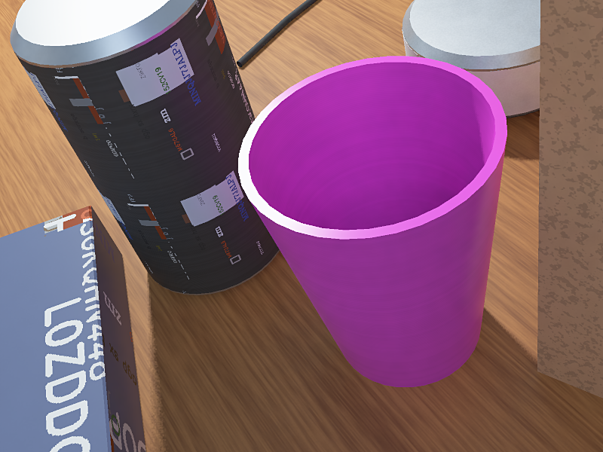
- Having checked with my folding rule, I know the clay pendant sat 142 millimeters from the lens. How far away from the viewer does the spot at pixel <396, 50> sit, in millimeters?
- 385 millimeters
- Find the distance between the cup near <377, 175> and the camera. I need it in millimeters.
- 254 millimeters
